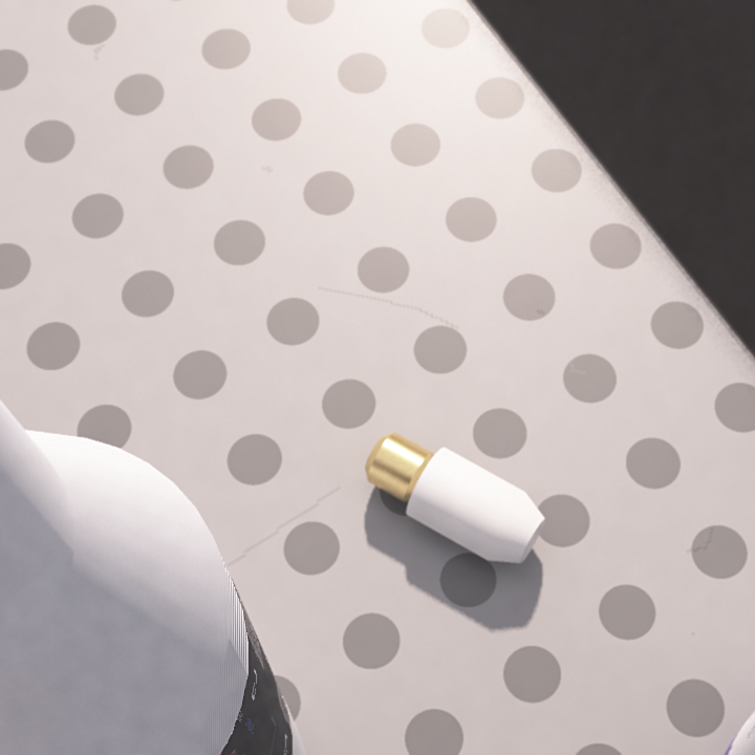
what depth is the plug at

37.4 centimeters

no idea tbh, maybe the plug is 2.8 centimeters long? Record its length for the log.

4.3 centimeters

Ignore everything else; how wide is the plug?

1.8 centimeters

